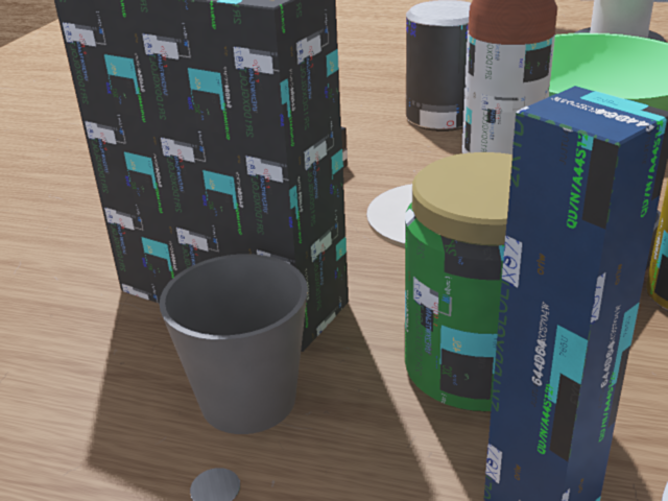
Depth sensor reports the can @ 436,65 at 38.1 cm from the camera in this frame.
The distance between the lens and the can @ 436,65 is 38.1 cm.
